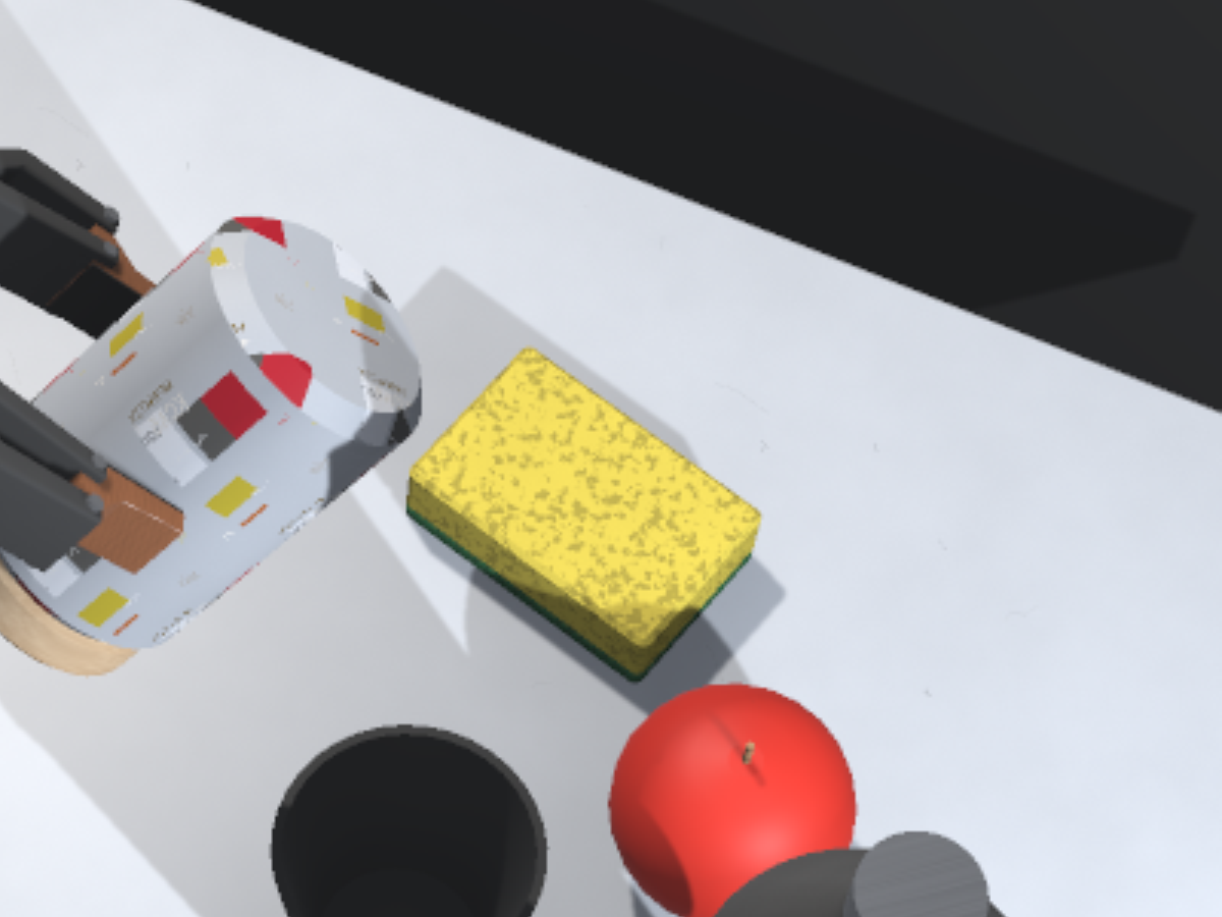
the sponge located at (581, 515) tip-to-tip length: 0.1 m
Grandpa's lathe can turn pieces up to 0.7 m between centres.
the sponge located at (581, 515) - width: 0.07 m
